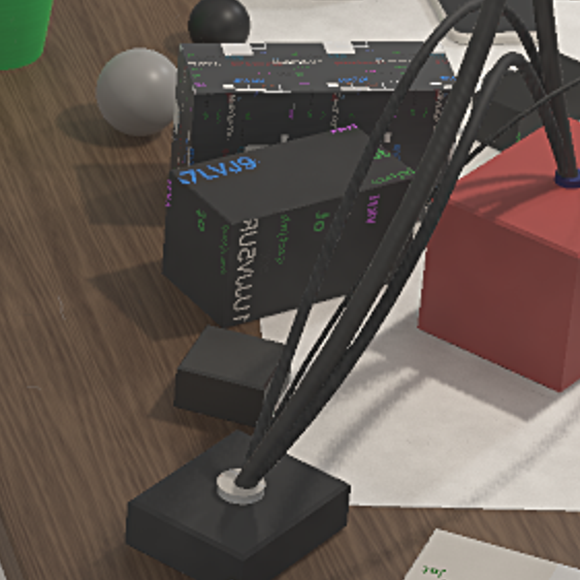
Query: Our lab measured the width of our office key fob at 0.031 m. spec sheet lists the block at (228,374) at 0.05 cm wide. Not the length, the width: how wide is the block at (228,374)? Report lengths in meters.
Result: About 0.05 m, going by the photo. Is 0.05 cm a typo?
